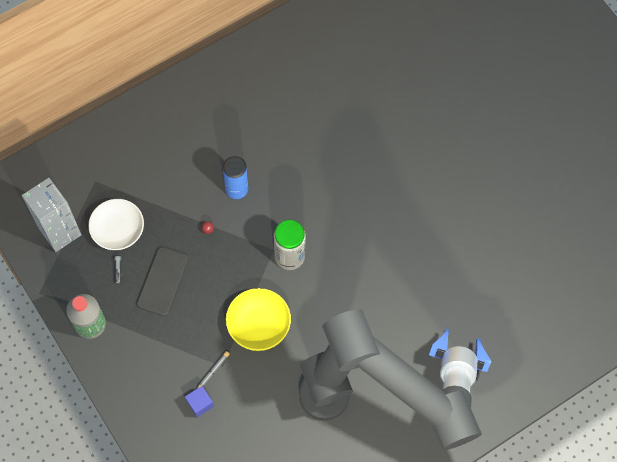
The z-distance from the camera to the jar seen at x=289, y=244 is 2.76 m.
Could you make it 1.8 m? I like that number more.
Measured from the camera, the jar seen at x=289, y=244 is 2.76 m away.
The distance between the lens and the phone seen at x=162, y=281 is 2.88 m.
